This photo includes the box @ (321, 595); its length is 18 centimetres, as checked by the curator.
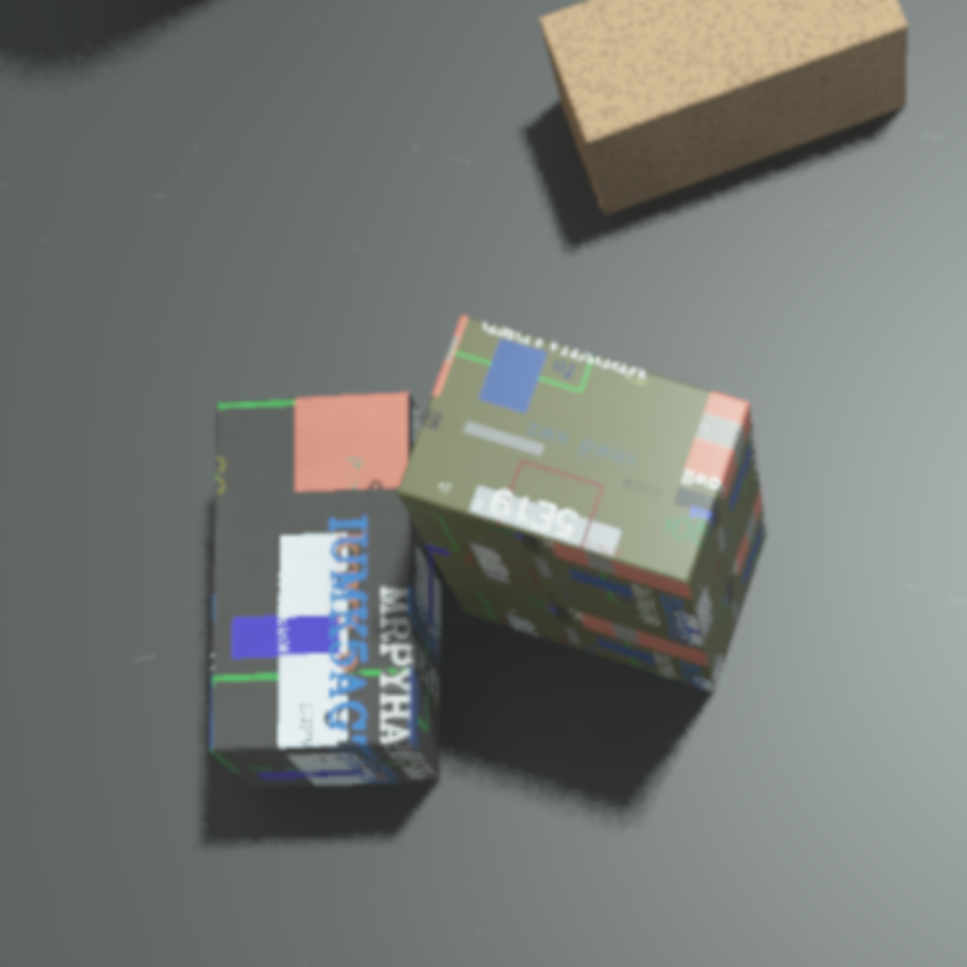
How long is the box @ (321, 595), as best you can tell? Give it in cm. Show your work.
Actual size = 18.0 cm (as stated)
No estimate is needed, so the answer is 18.0 cm.
